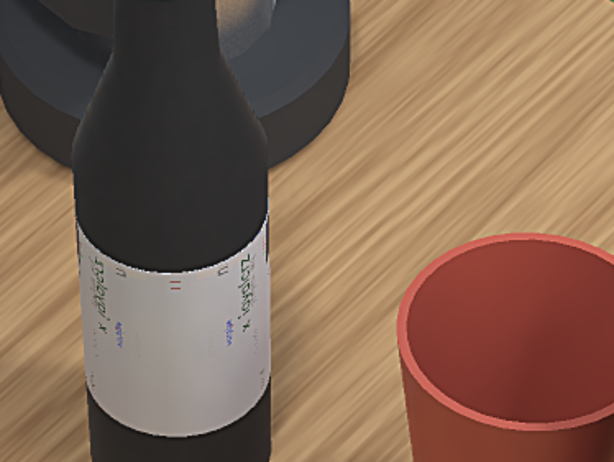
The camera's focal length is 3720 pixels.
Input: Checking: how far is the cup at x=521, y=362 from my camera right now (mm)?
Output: Relative to the camera, the cup at x=521, y=362 sits at a depth of 1172mm.
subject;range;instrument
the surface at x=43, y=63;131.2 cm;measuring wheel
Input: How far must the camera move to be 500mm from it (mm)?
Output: That would be 812mm.
